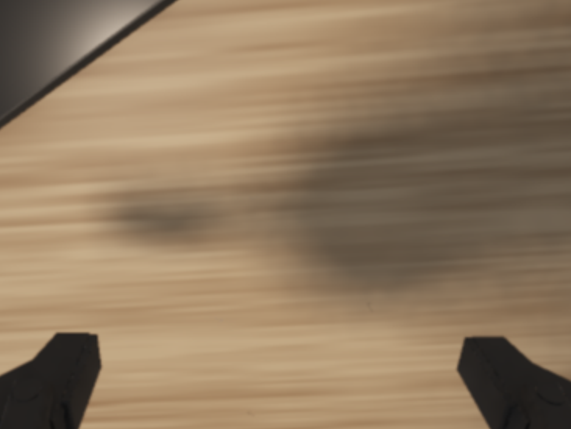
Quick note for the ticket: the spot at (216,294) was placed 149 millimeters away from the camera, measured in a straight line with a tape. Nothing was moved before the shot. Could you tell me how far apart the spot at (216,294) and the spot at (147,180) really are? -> 43 millimeters.
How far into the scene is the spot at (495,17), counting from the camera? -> 115 millimeters.
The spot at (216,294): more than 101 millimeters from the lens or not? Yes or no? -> Yes.
